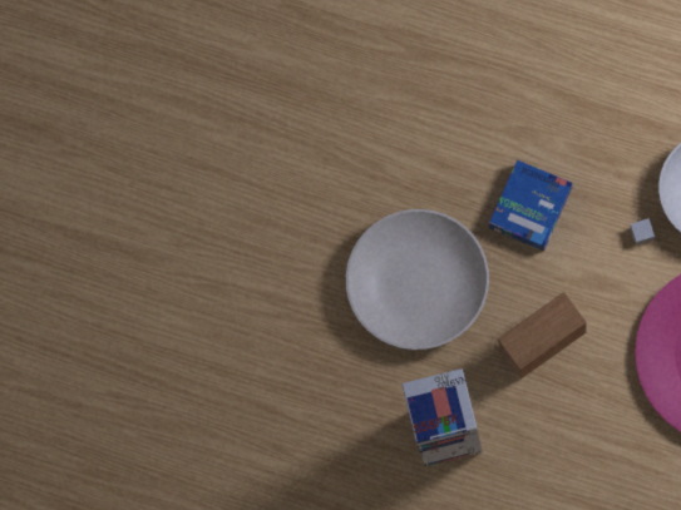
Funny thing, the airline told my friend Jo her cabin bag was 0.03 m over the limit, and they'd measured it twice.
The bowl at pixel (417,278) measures 0.17 m across.
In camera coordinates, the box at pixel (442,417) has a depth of 2.91 m.
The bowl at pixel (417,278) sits 3.13 m from the camera.
